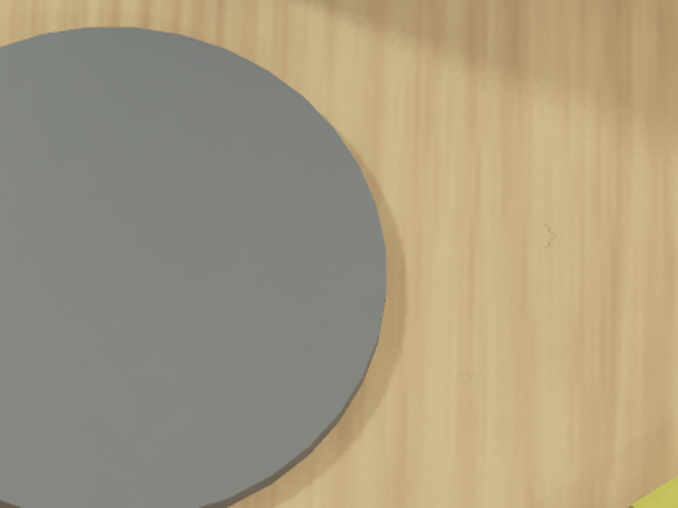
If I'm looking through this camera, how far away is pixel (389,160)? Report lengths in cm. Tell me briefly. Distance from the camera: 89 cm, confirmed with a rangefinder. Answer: Pixel (389,160) is at a depth of 89 cm.
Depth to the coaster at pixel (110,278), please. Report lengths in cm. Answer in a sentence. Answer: The z-distance from the camera to the coaster at pixel (110,278) is 87.2 cm.
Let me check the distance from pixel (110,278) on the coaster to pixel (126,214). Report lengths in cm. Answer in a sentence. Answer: The Euclidean distance from pixel (110,278) on the coaster to pixel (126,214) measures 1.3 cm.
